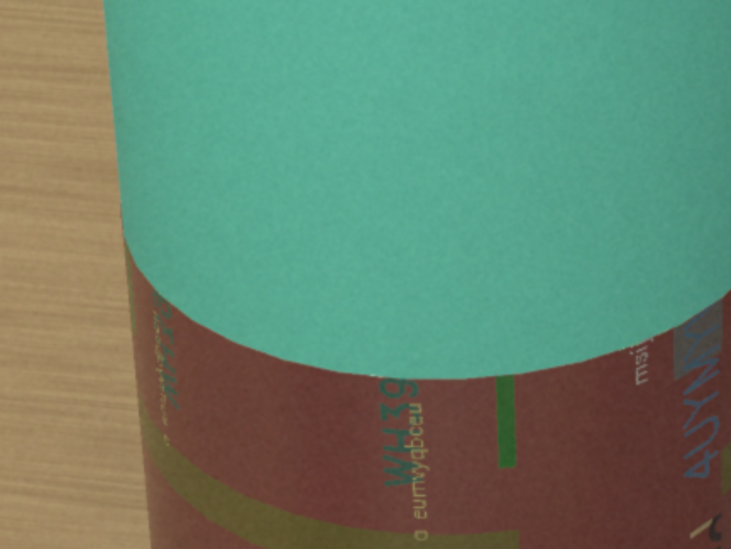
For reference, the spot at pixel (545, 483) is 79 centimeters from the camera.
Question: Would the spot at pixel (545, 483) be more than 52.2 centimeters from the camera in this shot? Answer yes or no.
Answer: Yes.

